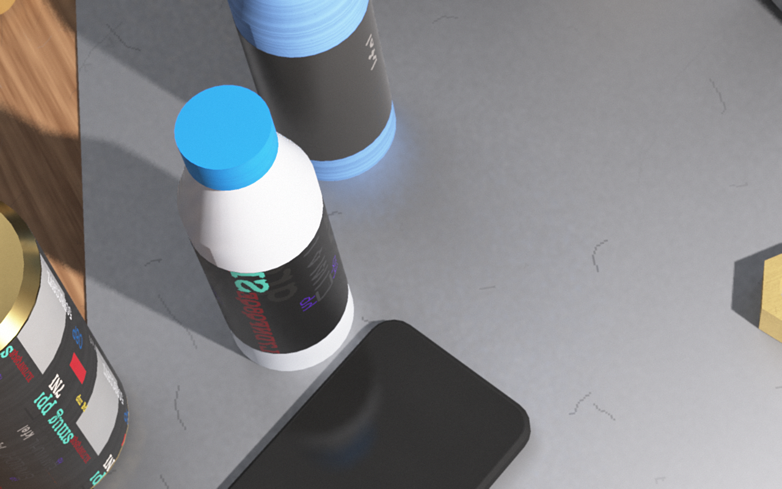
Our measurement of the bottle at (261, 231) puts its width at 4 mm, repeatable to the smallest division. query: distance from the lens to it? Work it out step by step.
4 mm can't be right, so I'll go by the picture.
Physical size ≈ 4.4 cm
Edge pixels: (194, 249), (324, 206)
Size in pixels = √((324 − 194)² + (249 − 206)²) = 137 px
Focal length ≈ 1870 px
Distance from the camera = focal length × physical size / size in pixels = 1870 × 4.4 / 137 = 60.1 cm
